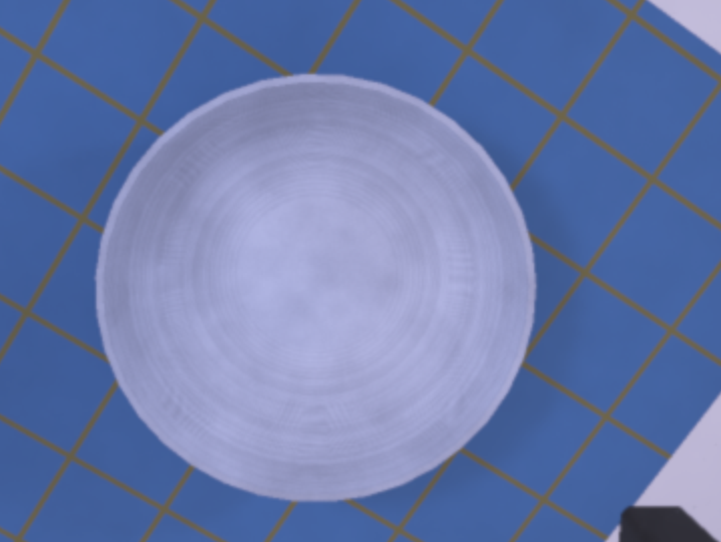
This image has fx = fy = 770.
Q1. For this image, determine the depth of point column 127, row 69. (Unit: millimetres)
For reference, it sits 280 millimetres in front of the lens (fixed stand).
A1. 280

